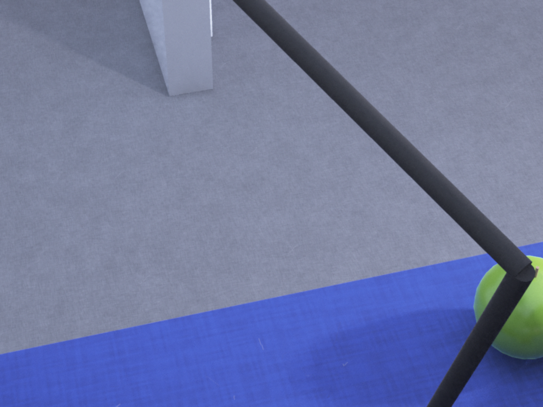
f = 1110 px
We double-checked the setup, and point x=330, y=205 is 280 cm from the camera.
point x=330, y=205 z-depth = 280 cm
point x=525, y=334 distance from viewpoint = 101.1 cm
